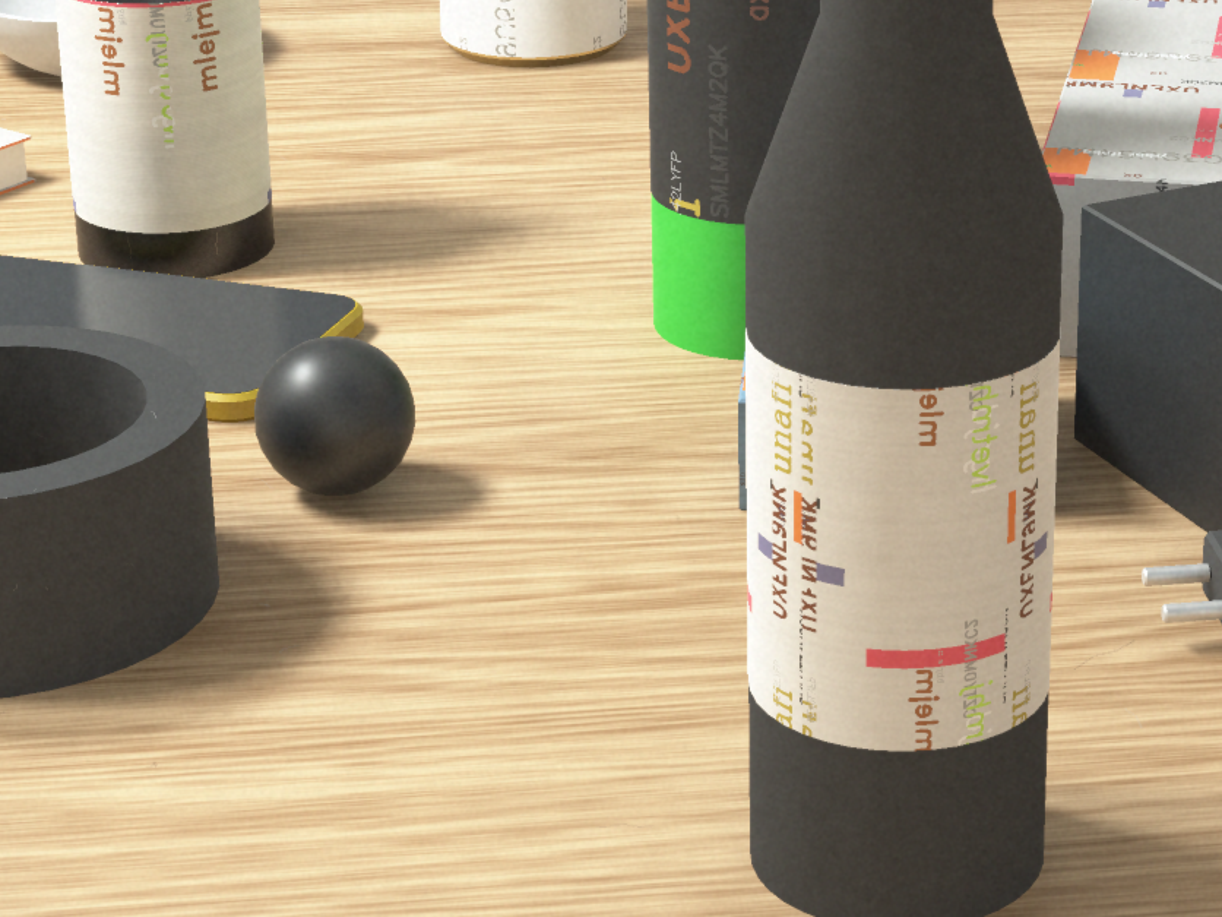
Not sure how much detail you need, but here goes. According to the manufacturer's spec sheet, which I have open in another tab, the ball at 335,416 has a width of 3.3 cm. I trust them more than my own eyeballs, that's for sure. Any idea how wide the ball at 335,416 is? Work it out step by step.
Actual size: about 3.3 cm (as stated)
No estimate is needed, so the answer is 3.3 cm.
